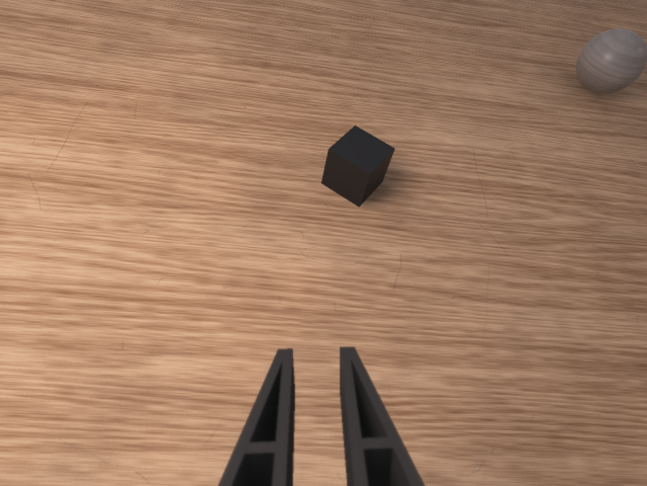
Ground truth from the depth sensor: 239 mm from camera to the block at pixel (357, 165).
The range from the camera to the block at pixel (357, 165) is 239 mm.
